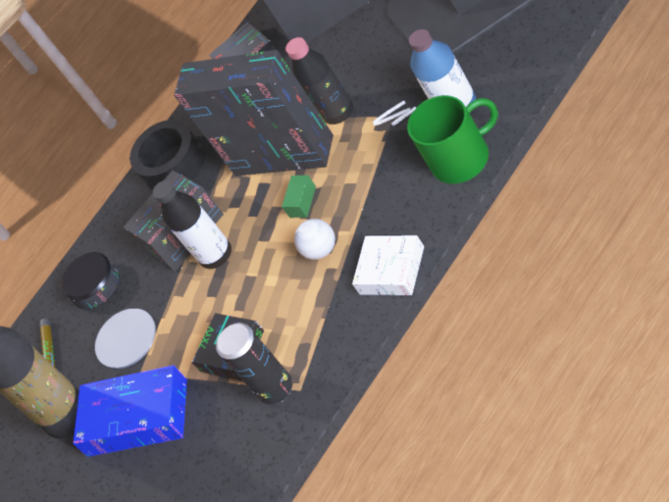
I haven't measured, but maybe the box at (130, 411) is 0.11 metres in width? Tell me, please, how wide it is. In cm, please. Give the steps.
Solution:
Depth: about 216.9 cm
Edges: (123, 376), (137, 446)
Size in the image = sqrt((137 - 123)^2 + (446 - 376)^2) = 71 px
Focal length: about 1570 px
Real size = depth * size in the image / focal length = 216.9 * 71 / 1570 = 9.8 cm
